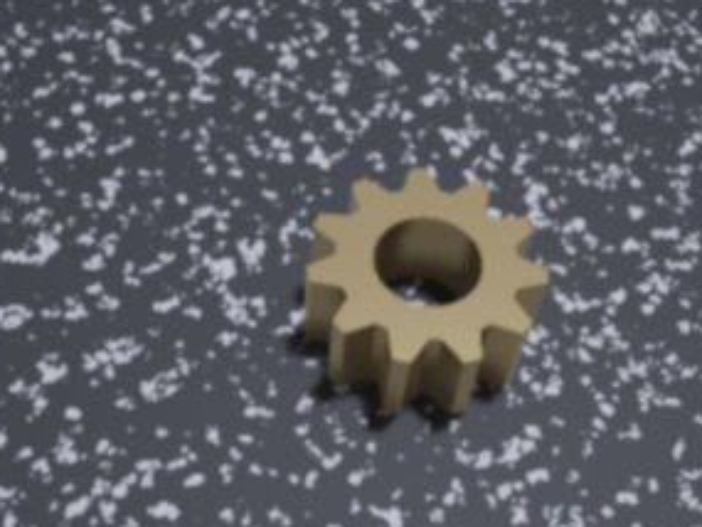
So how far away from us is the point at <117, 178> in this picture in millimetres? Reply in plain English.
Its depth is about 153 mm.
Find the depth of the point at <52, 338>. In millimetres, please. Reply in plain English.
Maybe 137 mm.
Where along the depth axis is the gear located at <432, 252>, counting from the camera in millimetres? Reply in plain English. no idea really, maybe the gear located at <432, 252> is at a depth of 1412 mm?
Around 142 mm.
